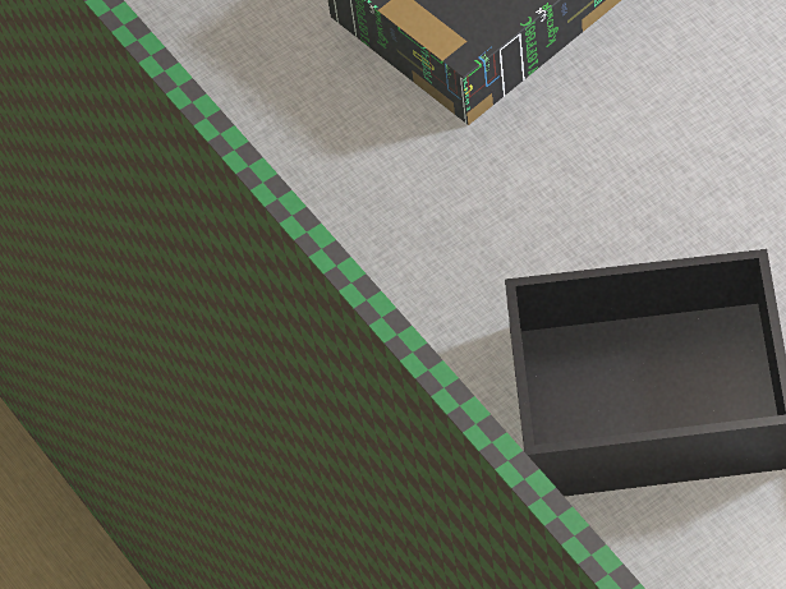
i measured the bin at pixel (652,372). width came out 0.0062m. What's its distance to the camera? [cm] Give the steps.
0.0062m can't be right, so I'll go by the picture.
Physical size ≈ 19.4 cm
Edge pixels: (518, 389), (784, 358)
Apparent size = √((784 - 518)² + (389 - 358)²) = 268 px
Focal length ≈ 3130 px
Distance = focal length × physical size / apparent size = 3130 × 19.4 / 268 = 226.6 cm
